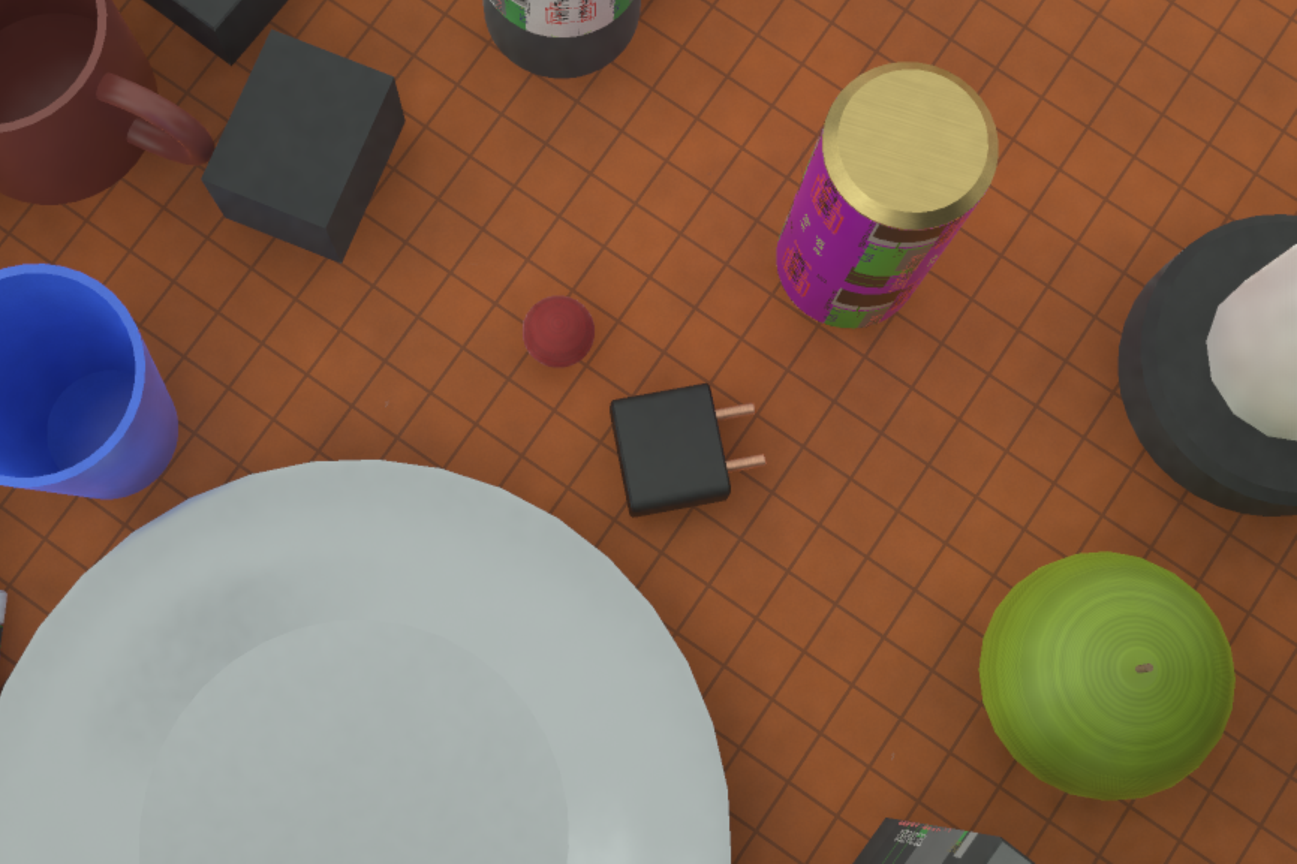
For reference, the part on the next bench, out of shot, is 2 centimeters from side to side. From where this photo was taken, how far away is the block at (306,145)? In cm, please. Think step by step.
True span ~ 6.0 cm
Edge pixels: (232, 112), (380, 178)
Span in pixels = sqrt((380 - 232)**2 + (178 - 112)**2) = 162 px
Focal length ~ 1820 px
Depth = focal length * true span / span in pixels = 1820 * 6.0 / 162 = 67.4 cm
